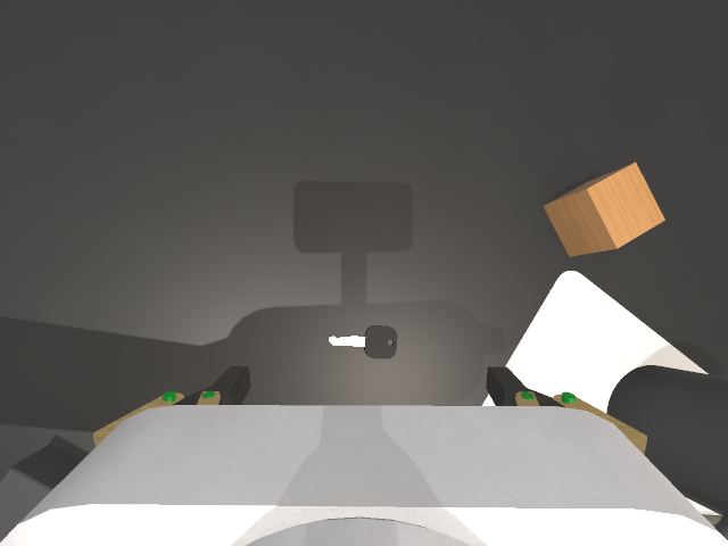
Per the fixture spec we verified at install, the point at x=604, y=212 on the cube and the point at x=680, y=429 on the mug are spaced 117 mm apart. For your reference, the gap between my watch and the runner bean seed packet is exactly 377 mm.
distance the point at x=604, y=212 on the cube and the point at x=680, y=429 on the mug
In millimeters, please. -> 117 mm
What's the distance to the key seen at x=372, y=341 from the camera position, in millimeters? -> 209 mm
